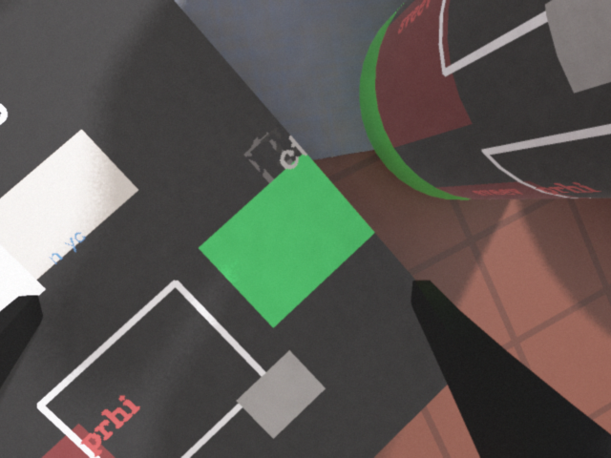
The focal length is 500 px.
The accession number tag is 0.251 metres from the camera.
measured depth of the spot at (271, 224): 0.135 metres
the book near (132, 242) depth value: 0.129 metres
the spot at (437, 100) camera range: 0.106 metres
